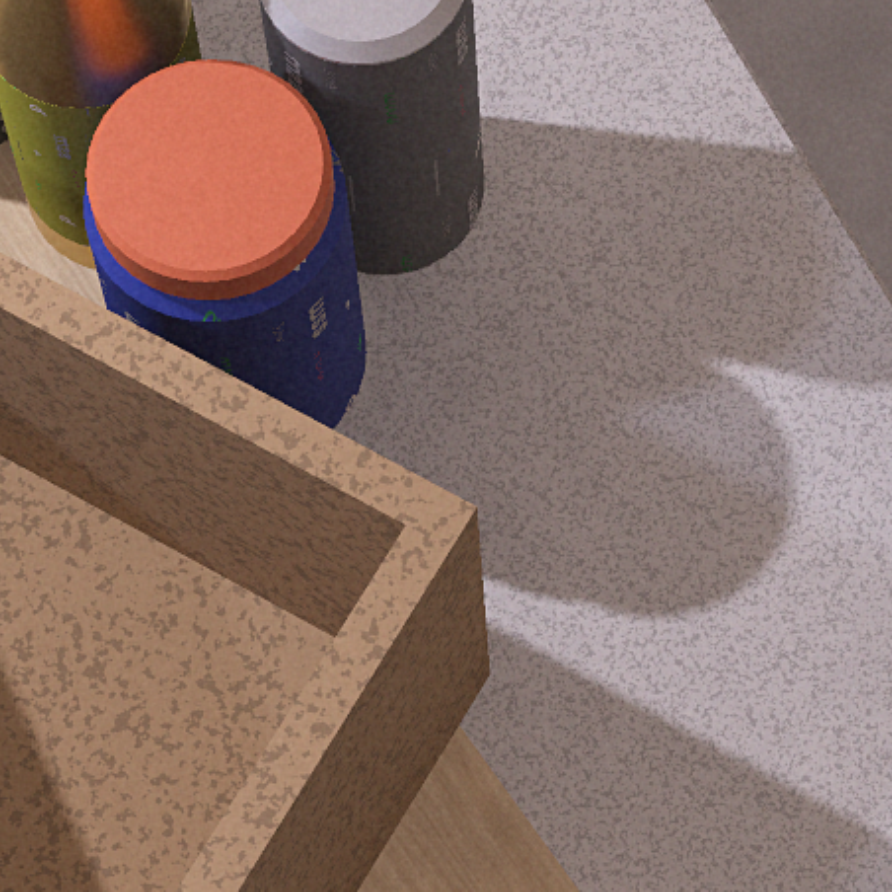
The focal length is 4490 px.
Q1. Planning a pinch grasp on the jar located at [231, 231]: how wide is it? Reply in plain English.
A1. I'd estimate 2.5 inches.

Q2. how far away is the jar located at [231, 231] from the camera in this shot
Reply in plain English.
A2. Somewhere near 42.9 inches.

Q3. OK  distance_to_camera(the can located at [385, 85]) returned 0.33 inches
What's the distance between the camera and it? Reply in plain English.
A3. That 0.33 inches doesn't fit this picture. I'd estimate 43.7 inches.

